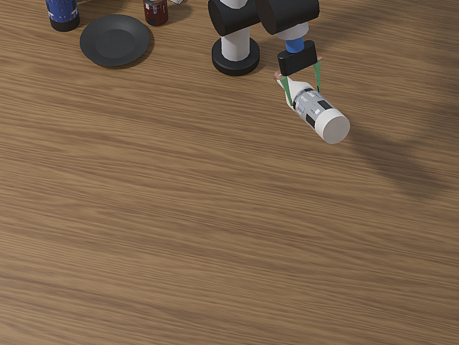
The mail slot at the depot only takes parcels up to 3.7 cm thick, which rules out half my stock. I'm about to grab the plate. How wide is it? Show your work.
Depth: about 293.3 cm
Edges: (80, 40), (149, 40)
Apparent size = 149 - 80 = 69 px
Focal length: about 1000 px
Physical size = depth * apparent size / focal length = 293.3 * 69 / 1000 = 20.2 cm
